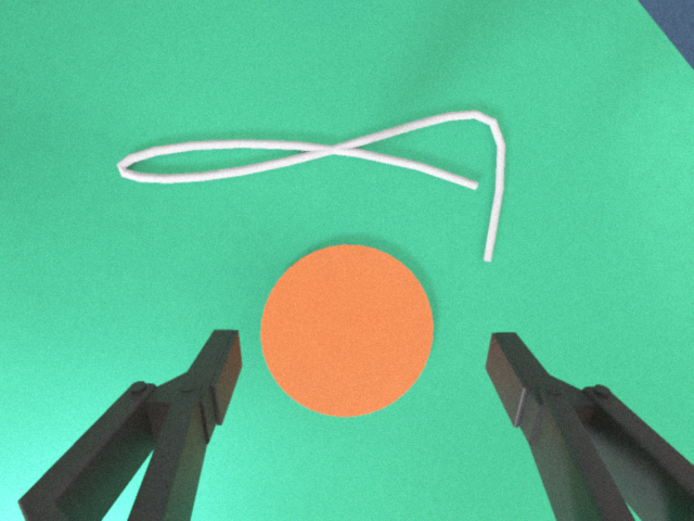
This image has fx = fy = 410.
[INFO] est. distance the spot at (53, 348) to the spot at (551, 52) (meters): 0.33
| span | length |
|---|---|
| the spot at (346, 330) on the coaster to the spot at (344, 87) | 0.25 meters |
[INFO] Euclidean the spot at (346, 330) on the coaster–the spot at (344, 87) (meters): 0.25
